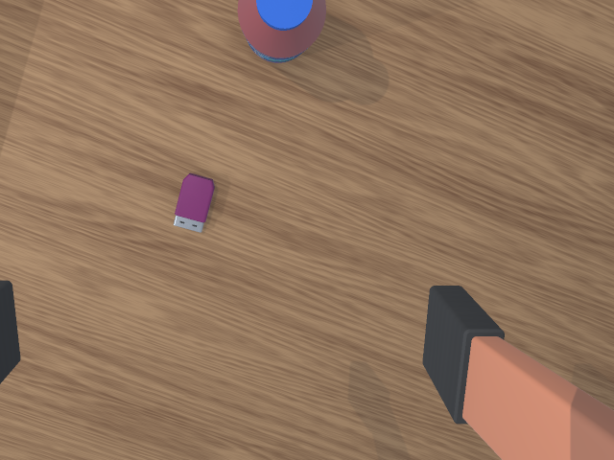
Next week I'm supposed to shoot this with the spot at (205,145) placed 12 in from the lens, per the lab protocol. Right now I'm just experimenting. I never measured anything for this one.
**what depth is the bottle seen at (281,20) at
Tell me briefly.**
Looks like 11.7 in.

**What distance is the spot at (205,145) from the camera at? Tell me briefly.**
19 in.

